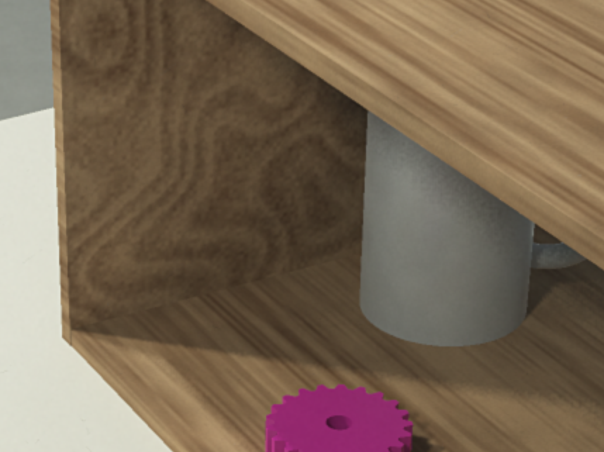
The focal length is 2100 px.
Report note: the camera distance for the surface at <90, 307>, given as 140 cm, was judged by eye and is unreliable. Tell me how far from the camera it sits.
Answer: 83.8 cm
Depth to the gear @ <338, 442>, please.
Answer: 73.9 cm
